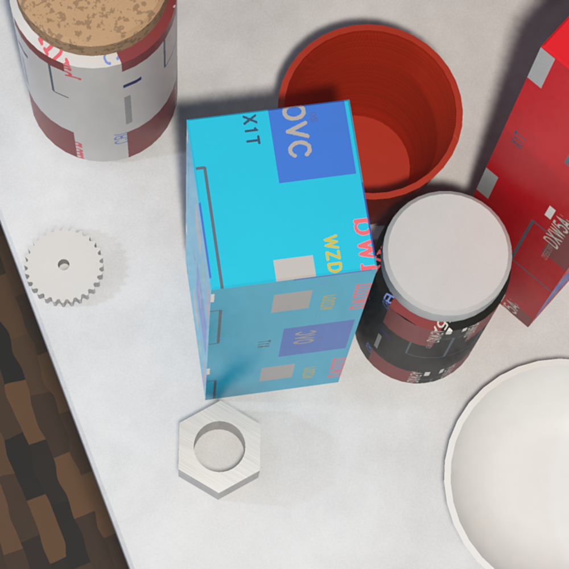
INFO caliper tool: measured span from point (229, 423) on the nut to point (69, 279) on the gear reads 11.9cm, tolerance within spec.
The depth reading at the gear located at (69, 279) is 109.6cm.
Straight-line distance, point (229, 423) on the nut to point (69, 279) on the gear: 11.9cm.
